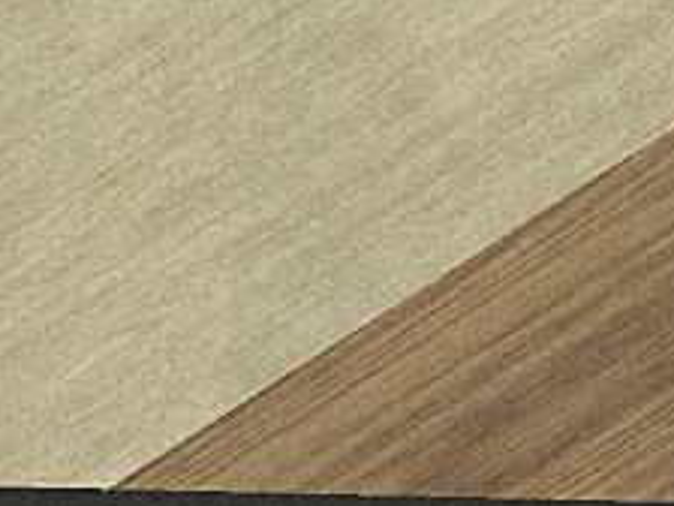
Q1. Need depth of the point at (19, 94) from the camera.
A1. ~154.9 centimetres

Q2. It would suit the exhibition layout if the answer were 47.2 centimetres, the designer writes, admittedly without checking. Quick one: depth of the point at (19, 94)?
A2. ~154.9 centimetres

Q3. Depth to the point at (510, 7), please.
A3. ~134.2 centimetres

